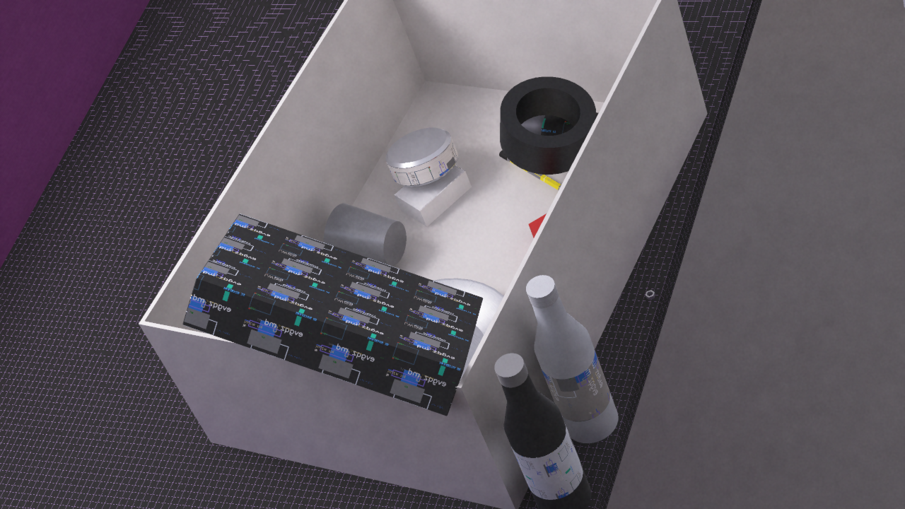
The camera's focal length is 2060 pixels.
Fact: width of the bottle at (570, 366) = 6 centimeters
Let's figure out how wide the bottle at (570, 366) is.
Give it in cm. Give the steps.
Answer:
Real size ≈ 6.0 cm, as given
No estimate is needed, so the answer is 6.0 cm.
